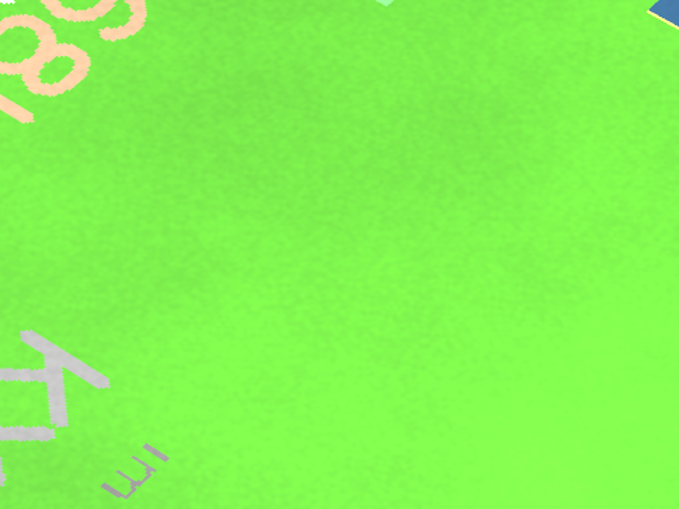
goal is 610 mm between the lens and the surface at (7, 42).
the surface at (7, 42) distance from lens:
443 mm
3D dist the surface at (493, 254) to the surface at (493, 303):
6 mm
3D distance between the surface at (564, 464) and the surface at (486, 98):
45 mm
